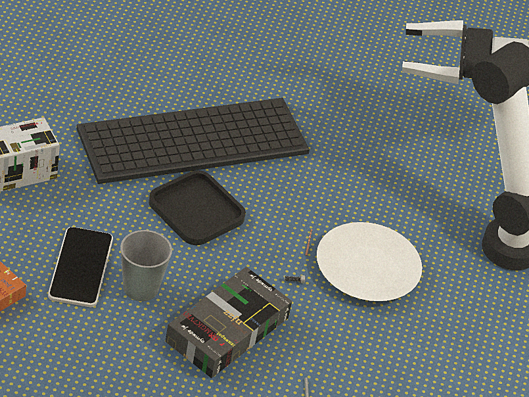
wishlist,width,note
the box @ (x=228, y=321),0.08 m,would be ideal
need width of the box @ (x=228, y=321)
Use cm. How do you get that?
Distance ≈ 248.8 cm
Edges: (207, 294), (249, 348)
Apparent span = √((249 - 207)² + (348 - 294)²) = 68 px
Focal length ≈ 1710 px
Real span = distance · apparent span / focal length = 248.8 · 68 / 1710 = 9.9 cm
